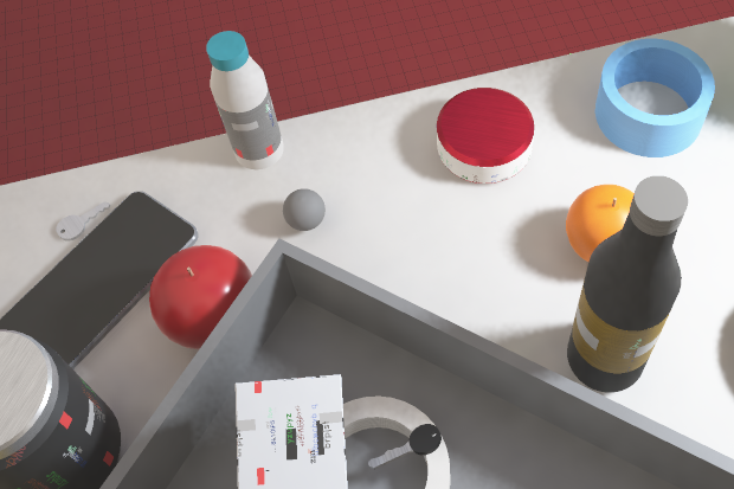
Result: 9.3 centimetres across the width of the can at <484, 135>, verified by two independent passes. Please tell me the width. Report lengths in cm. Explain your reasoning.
True size ≈ 9.3 cm (your figure)
No estimate is needed, so the answer is 9.3 cm.
